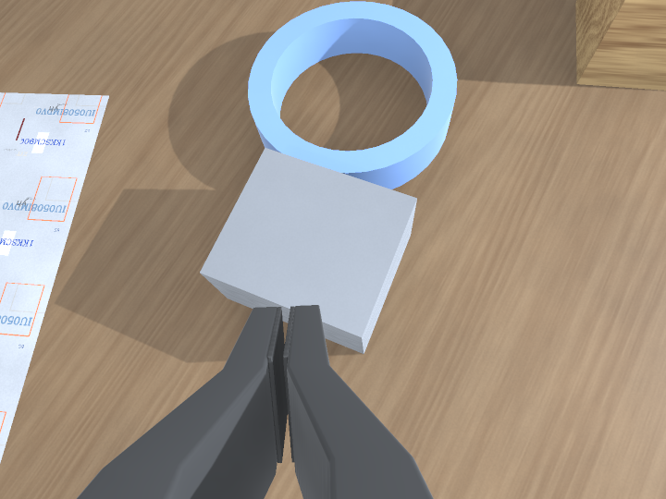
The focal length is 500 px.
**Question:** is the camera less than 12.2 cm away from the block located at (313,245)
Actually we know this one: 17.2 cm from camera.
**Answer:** No

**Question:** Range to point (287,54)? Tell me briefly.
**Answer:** The camera is 22.3 cm from point (287,54).

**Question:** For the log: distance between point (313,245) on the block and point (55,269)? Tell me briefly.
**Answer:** I get 12.2 cm.

